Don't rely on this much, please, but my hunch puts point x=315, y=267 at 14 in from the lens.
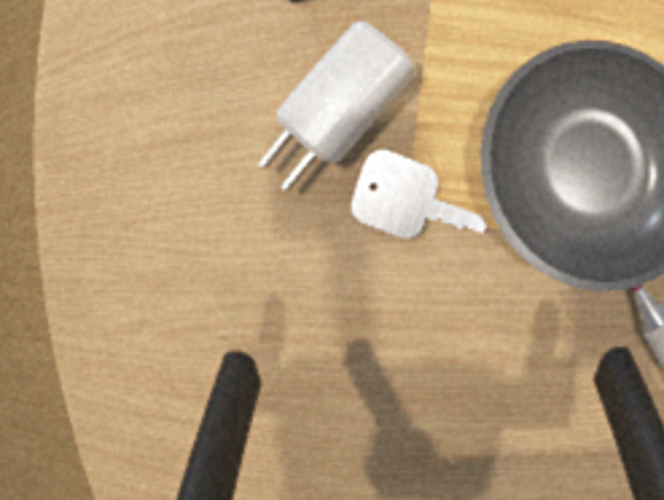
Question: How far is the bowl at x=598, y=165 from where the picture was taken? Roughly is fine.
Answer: 6 in

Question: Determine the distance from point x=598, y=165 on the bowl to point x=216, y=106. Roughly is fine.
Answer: 6 in

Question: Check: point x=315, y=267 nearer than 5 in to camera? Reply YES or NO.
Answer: NO

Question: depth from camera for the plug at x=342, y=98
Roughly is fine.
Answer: 6 in

